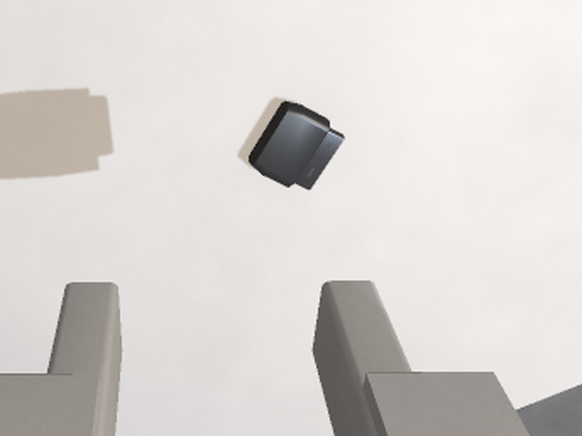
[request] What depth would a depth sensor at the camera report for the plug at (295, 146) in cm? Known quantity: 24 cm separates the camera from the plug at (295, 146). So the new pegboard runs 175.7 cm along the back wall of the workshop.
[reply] 24 cm
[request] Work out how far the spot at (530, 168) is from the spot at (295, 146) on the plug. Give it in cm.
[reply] approximately 10.6 cm
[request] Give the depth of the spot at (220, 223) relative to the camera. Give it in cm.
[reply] approximately 25.9 cm
